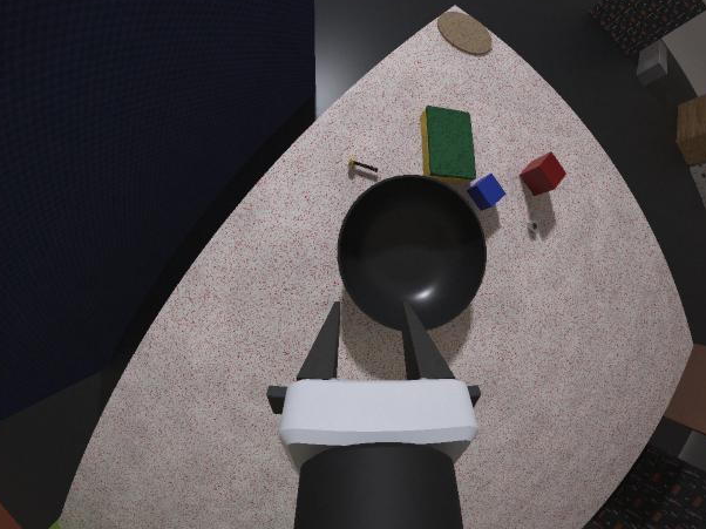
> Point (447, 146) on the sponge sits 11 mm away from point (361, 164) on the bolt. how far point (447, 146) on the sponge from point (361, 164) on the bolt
Roughly 11.2 centimeters. The 11 mm figure must have the wrong number or unit.
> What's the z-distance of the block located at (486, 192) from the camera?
approximately 35.3 centimeters
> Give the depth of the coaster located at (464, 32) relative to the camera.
approximately 38.2 centimeters
